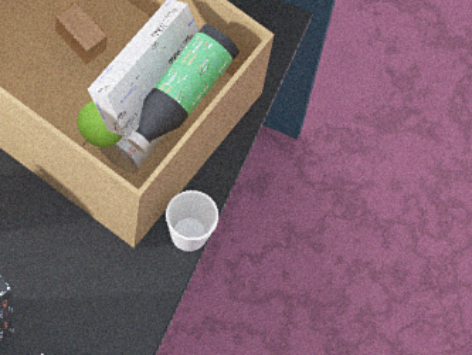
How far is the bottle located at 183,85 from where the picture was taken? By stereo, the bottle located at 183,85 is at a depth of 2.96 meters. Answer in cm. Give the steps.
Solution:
Distance = 296.0 cm (from the question)
There's nothing to calculate: the depth is 296.0 cm.
